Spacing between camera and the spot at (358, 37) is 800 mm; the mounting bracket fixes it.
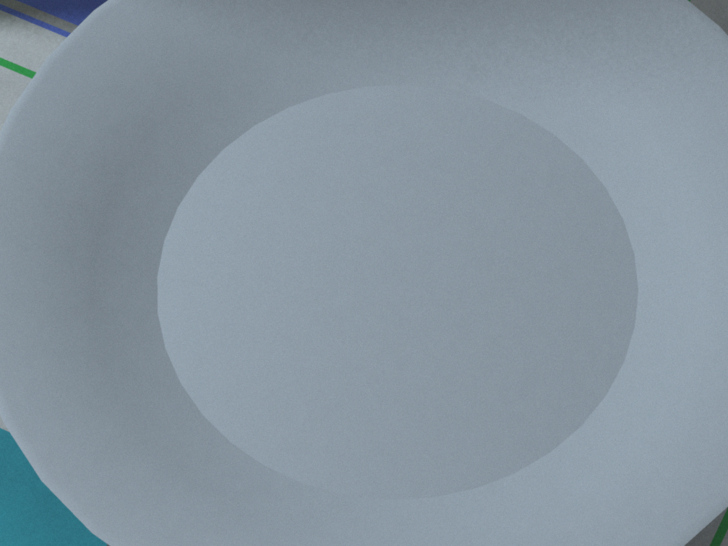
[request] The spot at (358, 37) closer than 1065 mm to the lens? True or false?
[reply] True
